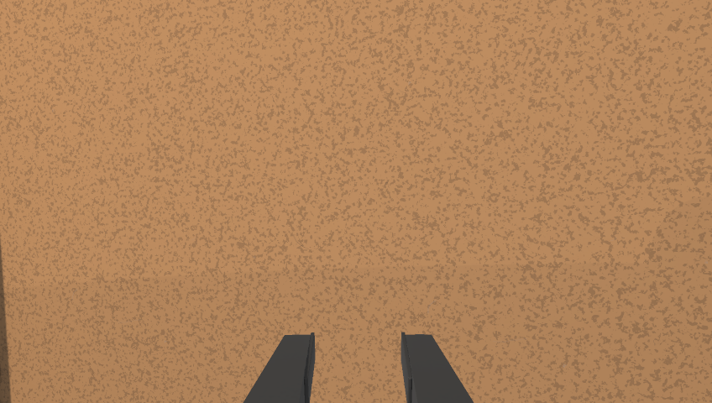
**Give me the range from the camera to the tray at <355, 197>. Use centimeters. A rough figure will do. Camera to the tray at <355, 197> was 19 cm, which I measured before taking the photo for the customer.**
19 cm

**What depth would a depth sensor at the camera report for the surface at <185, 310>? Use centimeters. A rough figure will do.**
about 21 cm

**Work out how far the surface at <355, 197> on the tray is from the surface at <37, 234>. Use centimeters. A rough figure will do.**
about 14 cm

